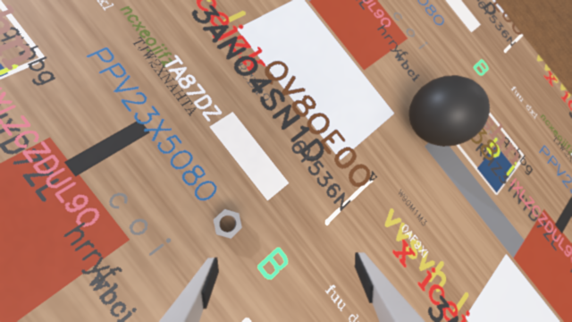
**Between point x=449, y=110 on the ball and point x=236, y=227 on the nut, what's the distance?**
202 millimetres

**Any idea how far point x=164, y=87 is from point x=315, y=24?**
165 millimetres

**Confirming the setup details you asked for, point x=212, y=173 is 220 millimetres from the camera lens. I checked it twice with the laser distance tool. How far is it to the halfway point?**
110 millimetres

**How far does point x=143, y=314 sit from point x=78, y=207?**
85 millimetres

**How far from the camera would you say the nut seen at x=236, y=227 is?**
206 millimetres

